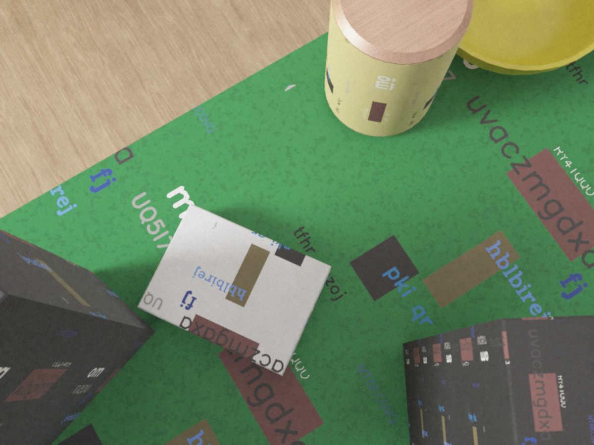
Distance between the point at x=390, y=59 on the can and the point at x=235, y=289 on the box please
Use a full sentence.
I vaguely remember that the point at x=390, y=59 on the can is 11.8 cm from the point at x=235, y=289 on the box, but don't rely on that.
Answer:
The distance from the point at x=390, y=59 on the can to the point at x=235, y=289 on the box is 15.8 cm.
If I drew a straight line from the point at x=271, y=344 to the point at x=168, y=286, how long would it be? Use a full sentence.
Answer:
From the point at x=271, y=344 to the point at x=168, y=286 it is 7.1 cm.
